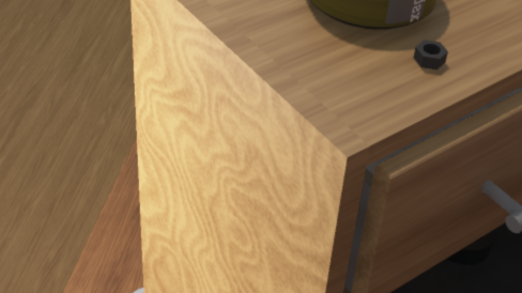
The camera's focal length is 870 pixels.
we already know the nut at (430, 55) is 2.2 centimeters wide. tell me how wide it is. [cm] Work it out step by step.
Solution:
Physical span = 2.2 cm (given)
There's nothing to calculate: the width is 2.2 cm.
